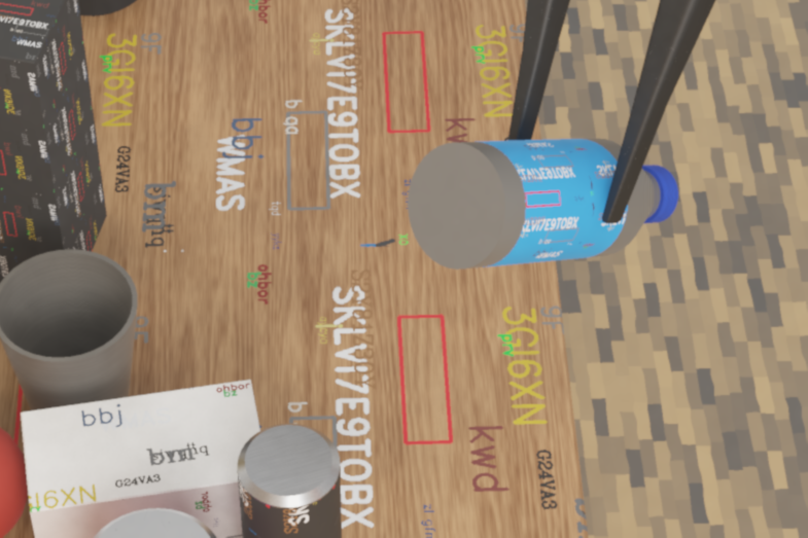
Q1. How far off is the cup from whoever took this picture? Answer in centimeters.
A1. Approximately 132.6 cm.

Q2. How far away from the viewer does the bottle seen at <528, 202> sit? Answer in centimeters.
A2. Approximately 101.9 cm.

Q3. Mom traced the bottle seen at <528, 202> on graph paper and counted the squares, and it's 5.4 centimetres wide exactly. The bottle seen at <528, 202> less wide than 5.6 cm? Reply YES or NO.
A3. YES.

